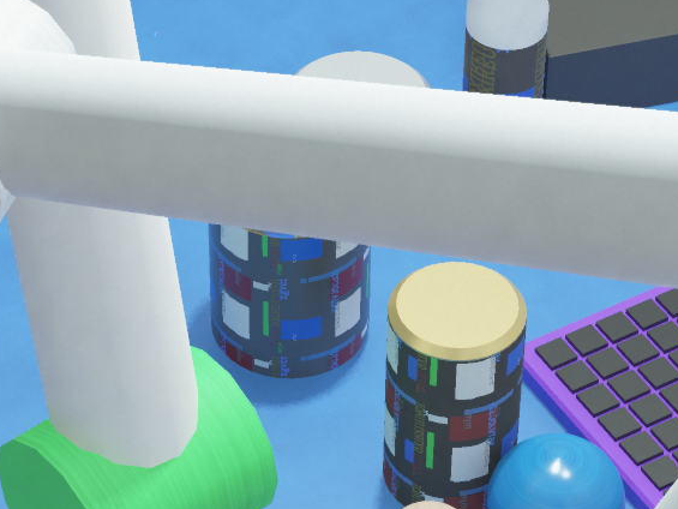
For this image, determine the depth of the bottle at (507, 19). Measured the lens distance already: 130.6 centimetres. 130.6 centimetres
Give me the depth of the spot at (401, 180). Roughly 64 centimetres
